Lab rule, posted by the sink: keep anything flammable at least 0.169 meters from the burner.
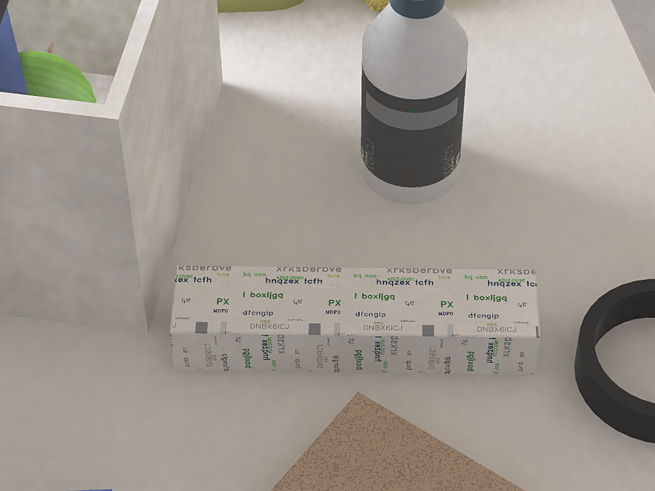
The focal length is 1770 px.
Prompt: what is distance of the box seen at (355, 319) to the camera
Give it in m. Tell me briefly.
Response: The box seen at (355, 319) is at a depth of 0.941 meters.

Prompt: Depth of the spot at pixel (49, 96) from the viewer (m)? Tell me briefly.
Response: Along the camera's viewing axis, the spot at pixel (49, 96) is 0.964 meters out.

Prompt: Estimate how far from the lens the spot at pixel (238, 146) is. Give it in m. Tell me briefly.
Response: The spot at pixel (238, 146) sits 1.07 meters from the camera.

